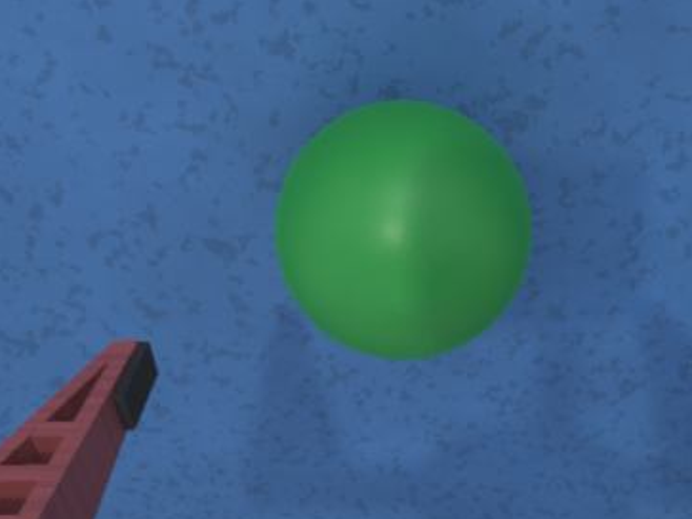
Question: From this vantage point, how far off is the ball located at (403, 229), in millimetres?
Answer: 166 mm

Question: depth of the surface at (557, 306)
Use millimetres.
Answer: 249 mm

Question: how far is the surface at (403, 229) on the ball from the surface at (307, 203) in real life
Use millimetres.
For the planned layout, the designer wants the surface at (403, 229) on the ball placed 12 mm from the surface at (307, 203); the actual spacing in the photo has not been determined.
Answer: 24 mm

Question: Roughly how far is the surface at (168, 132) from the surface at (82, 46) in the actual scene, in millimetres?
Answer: 30 mm

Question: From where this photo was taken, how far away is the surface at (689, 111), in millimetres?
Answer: 211 mm

